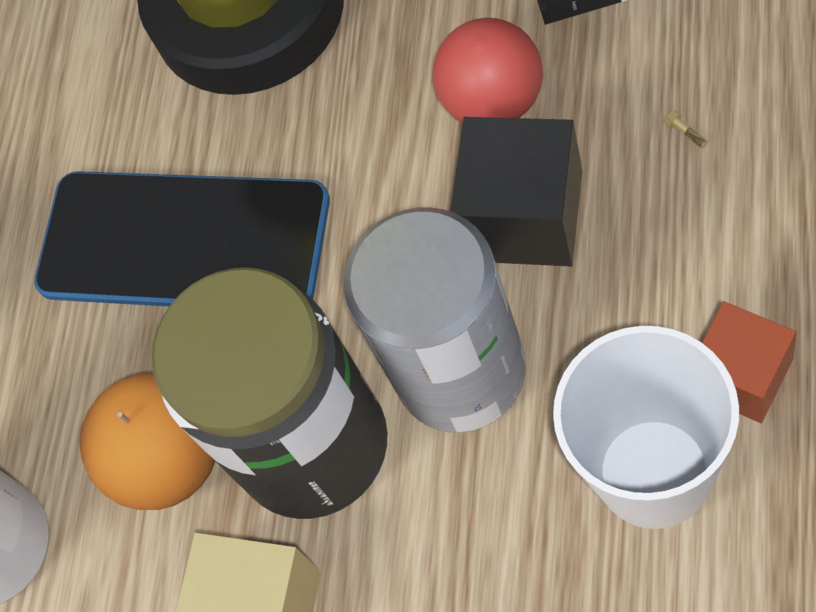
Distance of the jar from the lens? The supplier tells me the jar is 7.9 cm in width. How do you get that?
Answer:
True size: about 7.9 cm, as given
Edge pixels: (210, 455), (334, 331)
Apparent size = sqrt((334 - 210)^2 + (455 - 331)^2) = 175 px
Focal length: about 1550 px
Distance = focal length * true size / apparent size = 1550 * 7.9 / 175 = 70.0 cm
